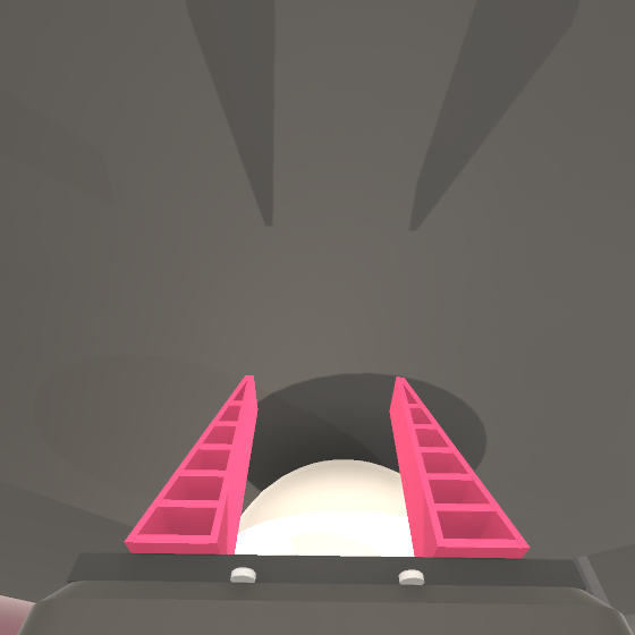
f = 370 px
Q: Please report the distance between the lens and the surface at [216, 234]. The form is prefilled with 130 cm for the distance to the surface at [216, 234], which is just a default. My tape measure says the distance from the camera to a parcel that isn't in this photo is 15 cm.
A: Roughly 14.2 cm from the viewpoint.
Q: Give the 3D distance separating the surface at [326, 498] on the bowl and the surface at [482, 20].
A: 19.4 cm or so.
